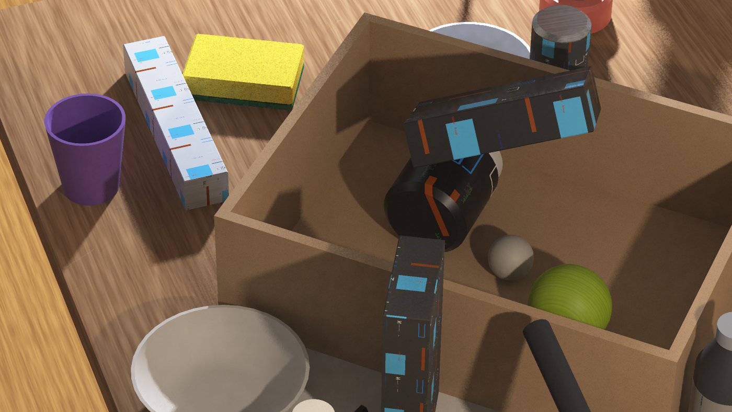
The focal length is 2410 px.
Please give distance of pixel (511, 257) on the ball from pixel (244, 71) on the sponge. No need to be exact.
0.4 meters

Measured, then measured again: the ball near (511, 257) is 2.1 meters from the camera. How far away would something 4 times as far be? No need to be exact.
8.4 meters

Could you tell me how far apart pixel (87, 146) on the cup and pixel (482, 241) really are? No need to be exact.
0.4 meters

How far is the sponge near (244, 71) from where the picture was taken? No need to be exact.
2.3 meters

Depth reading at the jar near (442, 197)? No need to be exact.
2.1 meters

